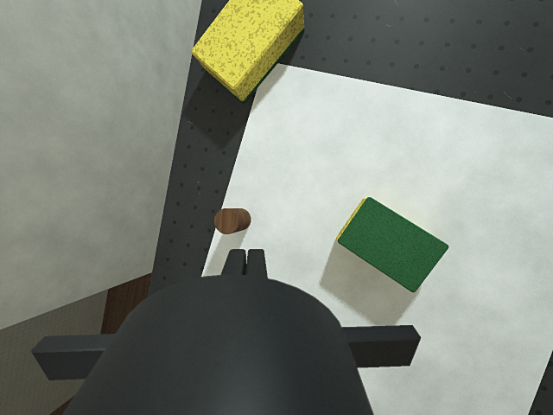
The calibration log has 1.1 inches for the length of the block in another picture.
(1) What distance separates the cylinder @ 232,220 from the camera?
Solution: Along the camera's viewing axis, the cylinder @ 232,220 is 9.3 inches out.
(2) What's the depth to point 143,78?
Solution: The distance from the camera to point 143,78 is 19.9 inches.
